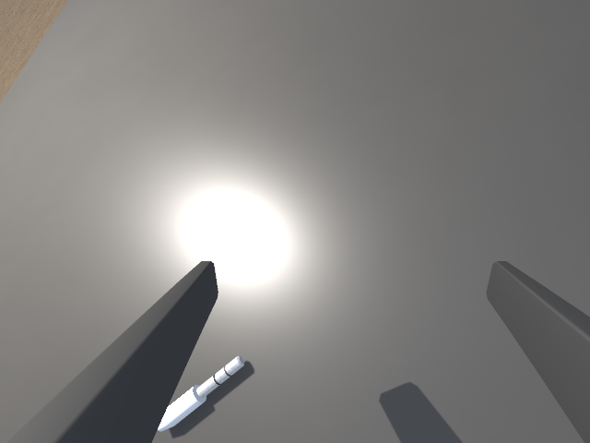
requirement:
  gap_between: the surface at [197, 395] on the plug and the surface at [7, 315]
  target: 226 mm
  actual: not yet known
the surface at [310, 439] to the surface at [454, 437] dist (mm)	67
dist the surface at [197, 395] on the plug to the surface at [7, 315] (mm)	201
